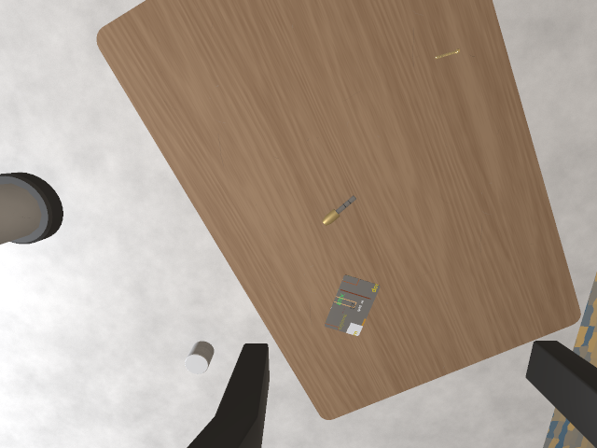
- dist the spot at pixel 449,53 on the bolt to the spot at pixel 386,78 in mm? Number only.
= 73
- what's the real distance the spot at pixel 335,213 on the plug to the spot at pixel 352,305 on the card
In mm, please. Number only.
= 141
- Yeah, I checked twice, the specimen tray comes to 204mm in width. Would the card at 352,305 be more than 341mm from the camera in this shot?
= Yes.
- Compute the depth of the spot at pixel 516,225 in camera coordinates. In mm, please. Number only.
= 386
